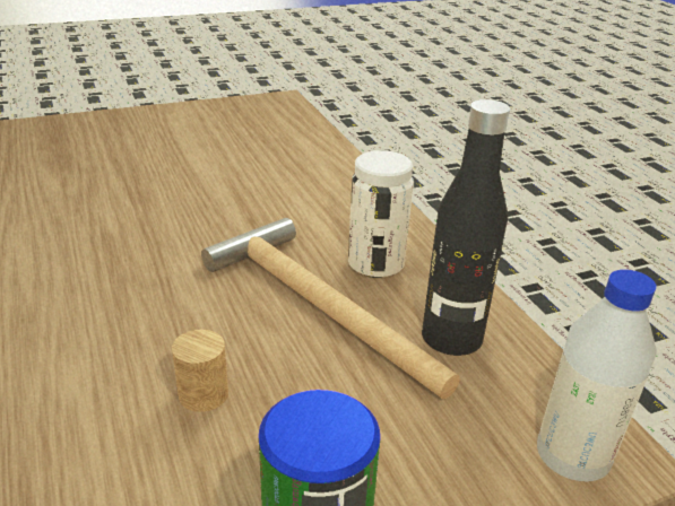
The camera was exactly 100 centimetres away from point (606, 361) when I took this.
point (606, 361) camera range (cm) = 100
